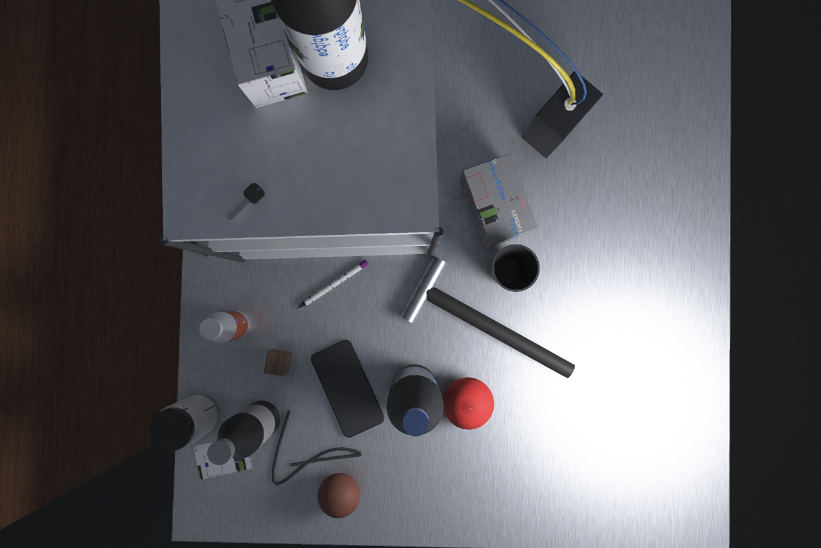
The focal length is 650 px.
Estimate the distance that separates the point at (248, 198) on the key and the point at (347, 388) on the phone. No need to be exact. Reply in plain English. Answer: Measured in 3D, the distance from the point at (248, 198) on the key to the point at (347, 388) on the phone is 43 centimeters.
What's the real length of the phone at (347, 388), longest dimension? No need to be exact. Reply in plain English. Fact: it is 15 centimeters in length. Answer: Along its longest axis, the phone at (347, 388) measures 15 centimeters.
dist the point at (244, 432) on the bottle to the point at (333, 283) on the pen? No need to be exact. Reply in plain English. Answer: From the point at (244, 432) on the bottle to the point at (333, 283) on the pen it is 29 centimeters.
